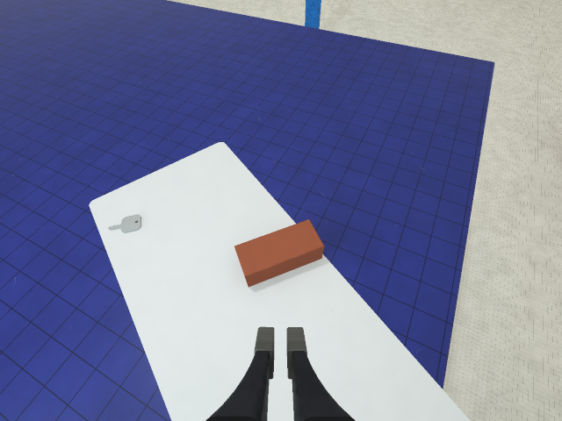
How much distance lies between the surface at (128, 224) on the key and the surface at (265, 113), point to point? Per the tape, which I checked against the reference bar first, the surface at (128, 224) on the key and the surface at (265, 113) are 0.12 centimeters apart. It looks closer to 32.1 centimeters, so I'd double-check that 0.12 centimeters.
